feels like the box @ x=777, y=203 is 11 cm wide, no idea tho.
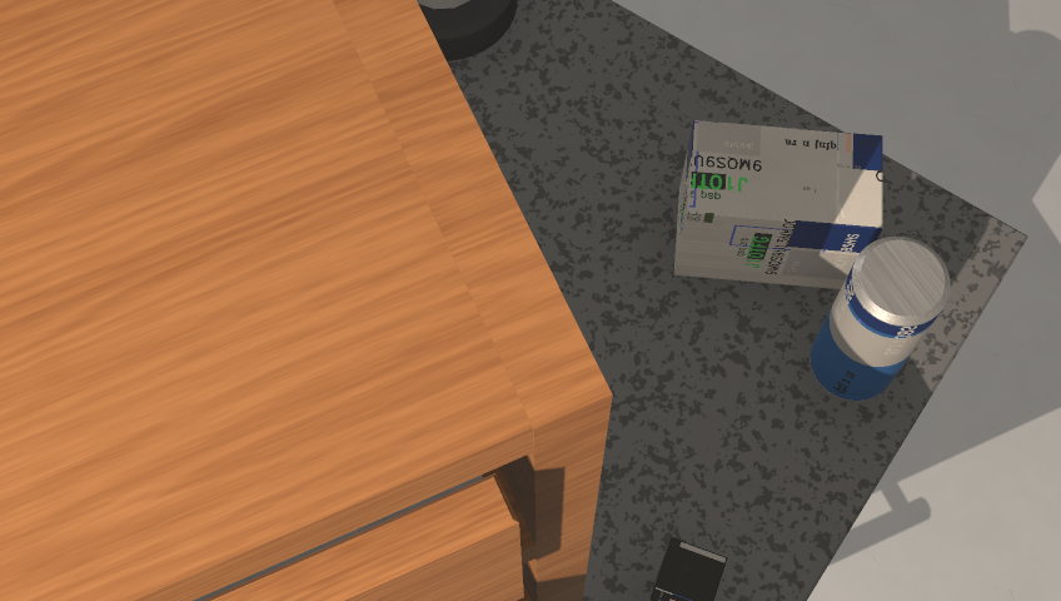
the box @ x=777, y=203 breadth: 12 cm
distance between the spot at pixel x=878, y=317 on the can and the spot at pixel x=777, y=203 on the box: 10 cm
